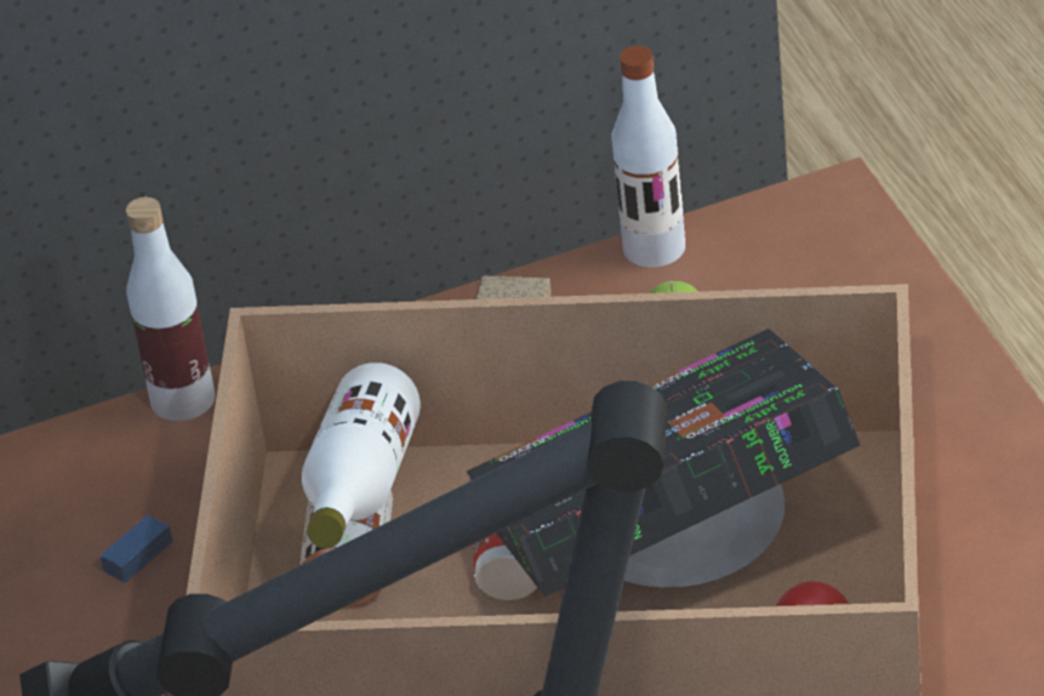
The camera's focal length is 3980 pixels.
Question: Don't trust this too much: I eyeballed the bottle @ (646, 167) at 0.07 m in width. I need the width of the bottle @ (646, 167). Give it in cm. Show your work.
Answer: Distance from the camera ≈ 371.7 cm
Opposite edges: (613, 159), (676, 153)
Size in the image = √((676 − 613)² + (159 − 153)²) = 63 px
True size = distance from the camera × size in the image ÷ focal length = 371.7 × 63 ÷ 3980 = 5.9 cm
